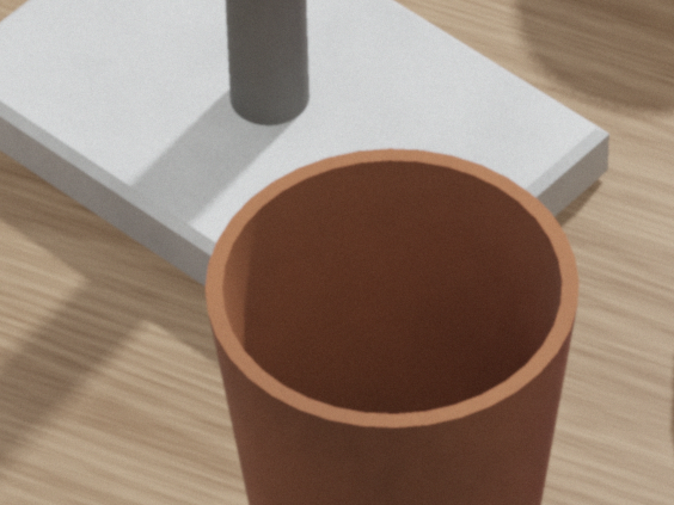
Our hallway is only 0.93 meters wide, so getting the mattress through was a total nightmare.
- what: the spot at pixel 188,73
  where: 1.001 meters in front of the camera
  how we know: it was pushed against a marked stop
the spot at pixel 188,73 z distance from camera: 1.001 meters
